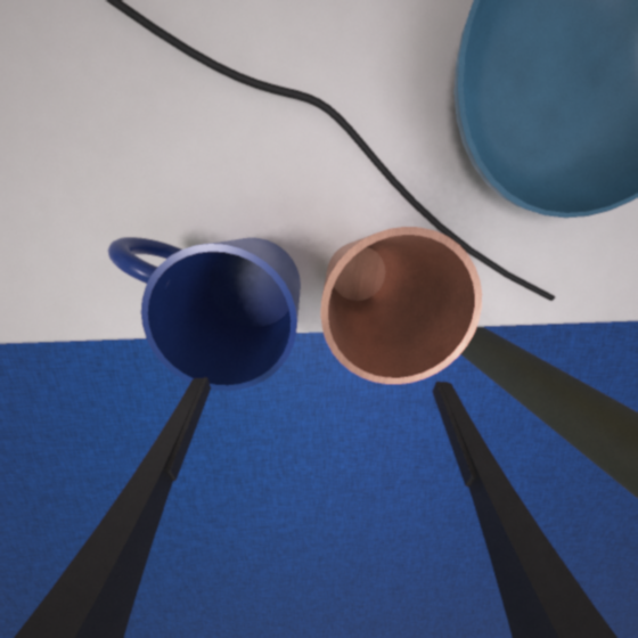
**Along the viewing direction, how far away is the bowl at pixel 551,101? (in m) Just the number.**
0.197

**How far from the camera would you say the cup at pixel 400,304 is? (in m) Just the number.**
0.19

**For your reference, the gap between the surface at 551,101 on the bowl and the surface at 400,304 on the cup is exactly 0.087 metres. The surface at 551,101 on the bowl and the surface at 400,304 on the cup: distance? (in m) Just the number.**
0.087

